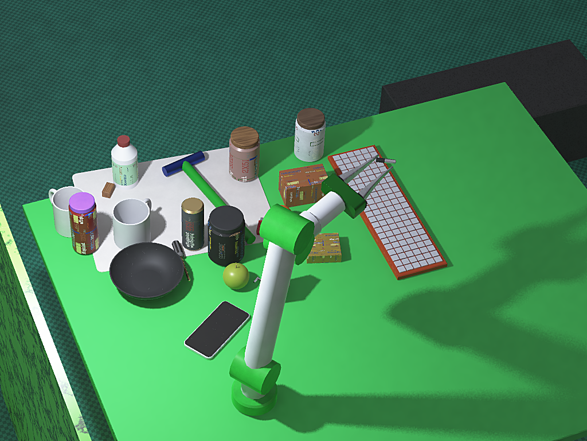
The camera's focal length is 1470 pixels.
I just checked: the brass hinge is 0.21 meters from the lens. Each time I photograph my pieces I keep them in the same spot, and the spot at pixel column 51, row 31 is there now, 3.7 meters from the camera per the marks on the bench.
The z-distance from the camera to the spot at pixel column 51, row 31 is 3.7 meters.
